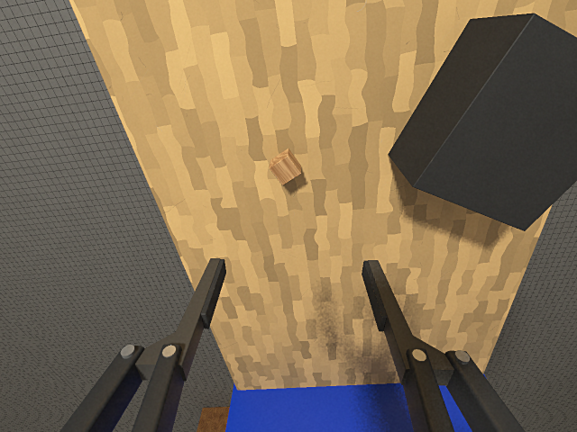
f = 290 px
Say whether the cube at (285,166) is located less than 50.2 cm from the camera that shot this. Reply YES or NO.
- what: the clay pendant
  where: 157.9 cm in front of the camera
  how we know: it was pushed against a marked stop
YES
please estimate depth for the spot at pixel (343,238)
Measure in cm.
44.1
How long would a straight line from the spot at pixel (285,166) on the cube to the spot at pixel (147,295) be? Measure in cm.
152.8
